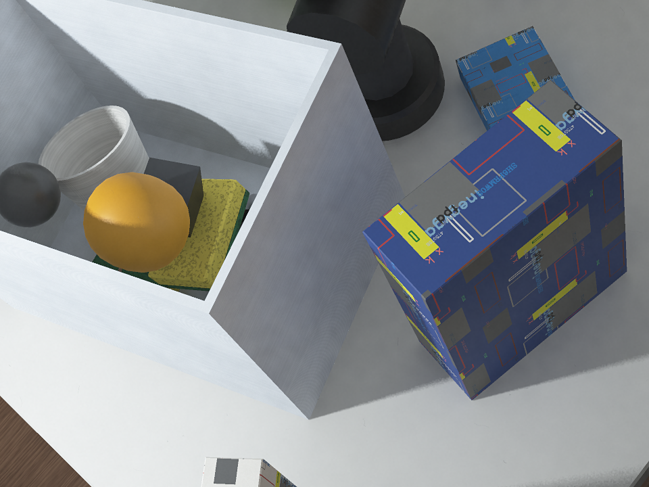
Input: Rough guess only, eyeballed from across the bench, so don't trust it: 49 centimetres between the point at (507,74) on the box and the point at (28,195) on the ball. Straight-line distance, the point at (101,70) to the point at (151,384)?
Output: 26 centimetres.
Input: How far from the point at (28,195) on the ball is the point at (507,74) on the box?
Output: 39 centimetres.
